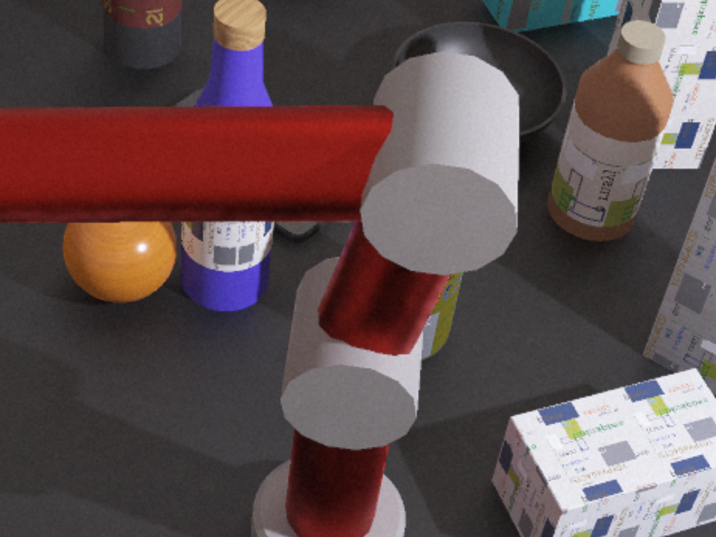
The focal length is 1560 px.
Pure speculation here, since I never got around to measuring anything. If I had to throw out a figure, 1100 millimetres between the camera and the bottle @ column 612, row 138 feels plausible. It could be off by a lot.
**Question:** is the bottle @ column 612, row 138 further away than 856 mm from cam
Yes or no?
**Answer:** yes

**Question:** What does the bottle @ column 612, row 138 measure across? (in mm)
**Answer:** 64 mm

